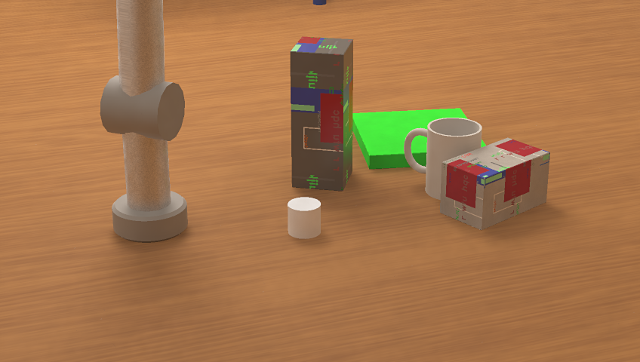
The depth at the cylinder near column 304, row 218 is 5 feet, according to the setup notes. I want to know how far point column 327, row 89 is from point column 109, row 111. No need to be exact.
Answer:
About 1 foot.
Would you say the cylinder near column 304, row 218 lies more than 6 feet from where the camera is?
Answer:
No.
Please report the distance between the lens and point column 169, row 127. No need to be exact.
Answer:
About 5 feet.
